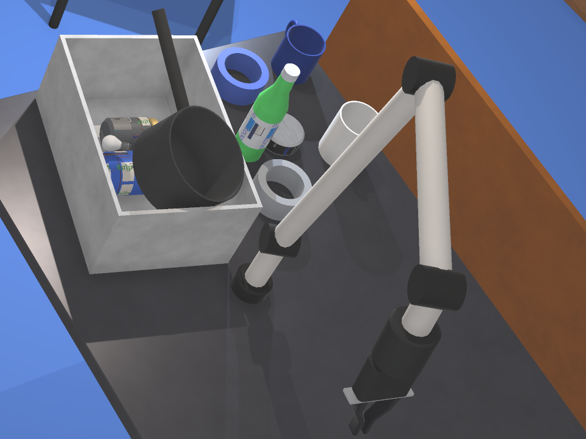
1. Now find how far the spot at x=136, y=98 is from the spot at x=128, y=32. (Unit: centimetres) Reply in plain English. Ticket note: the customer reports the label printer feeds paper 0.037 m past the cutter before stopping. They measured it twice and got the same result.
I get 139cm.
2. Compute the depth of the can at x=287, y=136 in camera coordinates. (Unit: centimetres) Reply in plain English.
That's 273cm.
